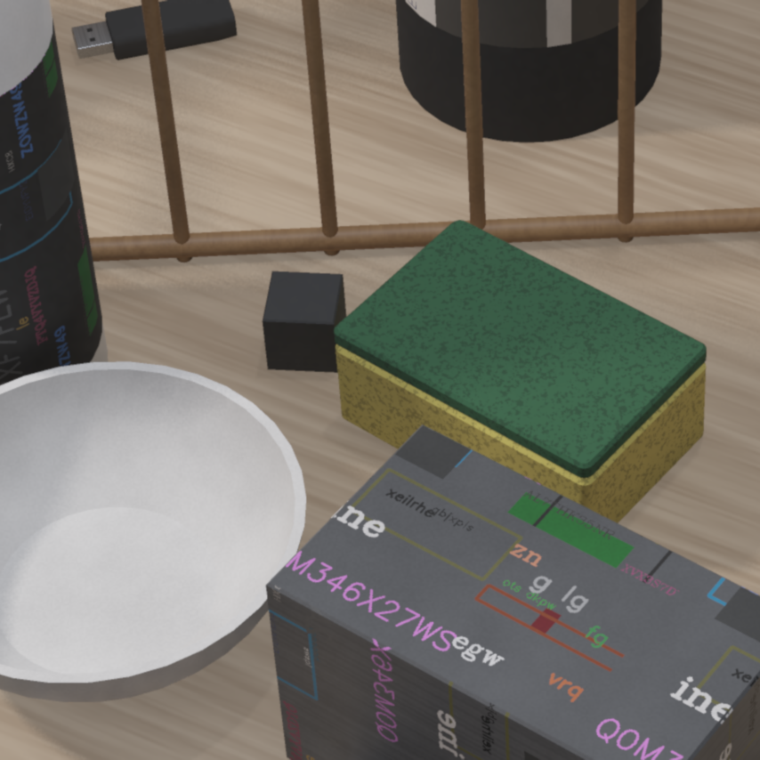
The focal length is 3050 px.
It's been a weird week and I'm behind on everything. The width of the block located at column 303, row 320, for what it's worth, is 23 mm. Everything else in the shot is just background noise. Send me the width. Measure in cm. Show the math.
True size = 2.3 cm (your figure)
So the width is 2.3 cm.
